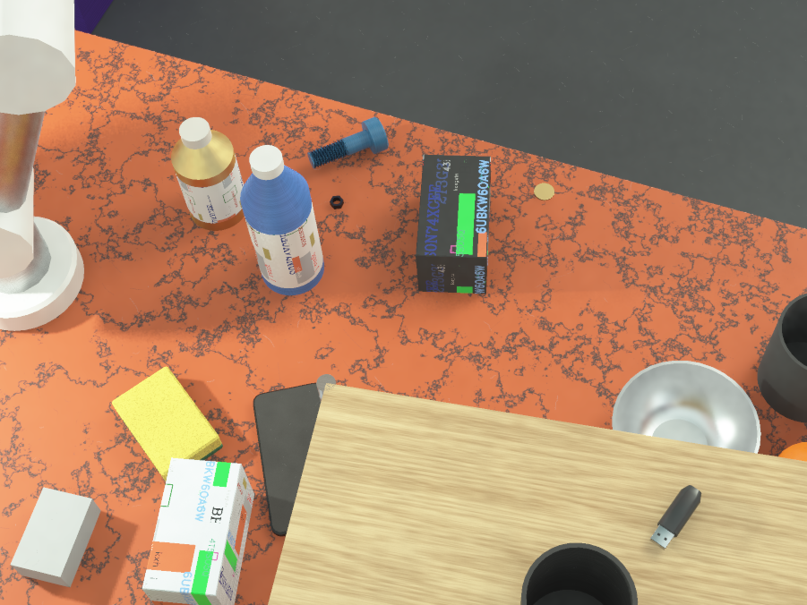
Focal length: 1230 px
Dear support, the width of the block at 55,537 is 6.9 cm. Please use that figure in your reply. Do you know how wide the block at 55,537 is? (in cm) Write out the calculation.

Actual span ≈ 6.9 cm, as given
There's nothing to calculate: the width is 6.9 cm.
